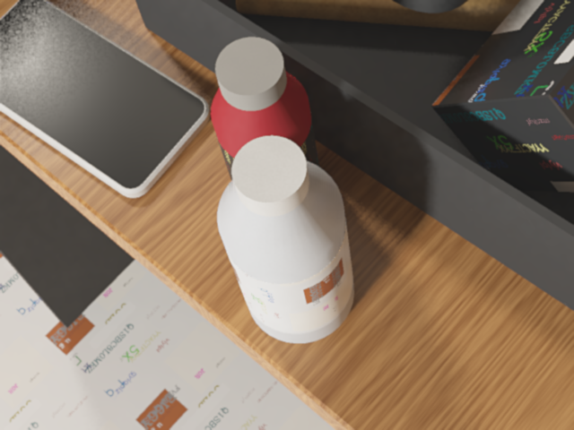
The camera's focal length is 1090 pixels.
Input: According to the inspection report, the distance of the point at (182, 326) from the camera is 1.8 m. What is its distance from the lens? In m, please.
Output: 1.8
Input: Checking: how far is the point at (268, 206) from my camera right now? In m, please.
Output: 0.517
